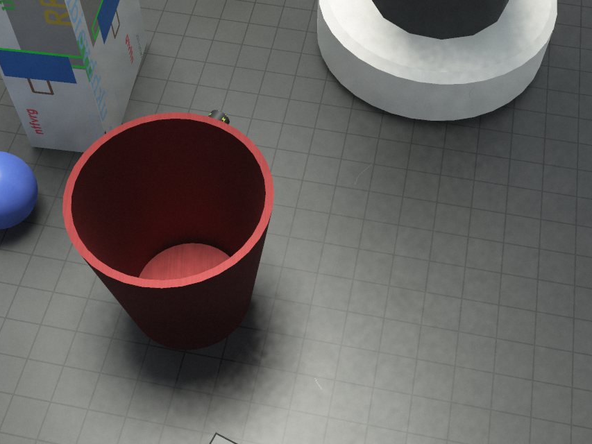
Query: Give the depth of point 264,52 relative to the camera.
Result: 17.6 in.
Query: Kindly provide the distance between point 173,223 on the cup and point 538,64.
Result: 7.9 in.
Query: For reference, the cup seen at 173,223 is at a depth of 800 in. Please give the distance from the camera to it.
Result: Roughly 14.5 in. The 800 in figure must have the wrong number or unit.
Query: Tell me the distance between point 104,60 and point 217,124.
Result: 3.6 in.
